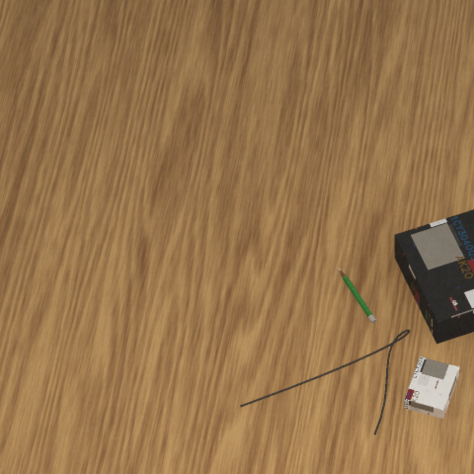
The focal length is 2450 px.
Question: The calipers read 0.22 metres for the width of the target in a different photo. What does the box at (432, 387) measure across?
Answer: Roughly 0.07 metres.

